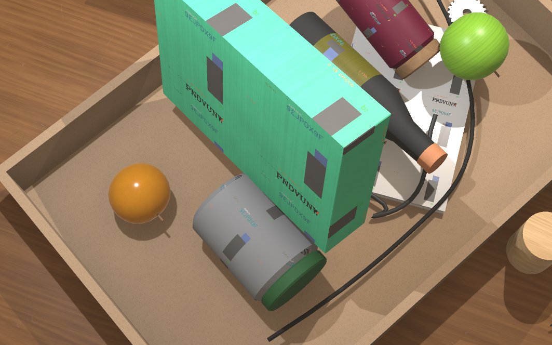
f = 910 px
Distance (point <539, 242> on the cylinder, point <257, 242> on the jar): 29.4 centimetres.
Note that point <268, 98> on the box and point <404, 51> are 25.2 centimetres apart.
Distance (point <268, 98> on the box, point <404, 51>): 25.2 centimetres.
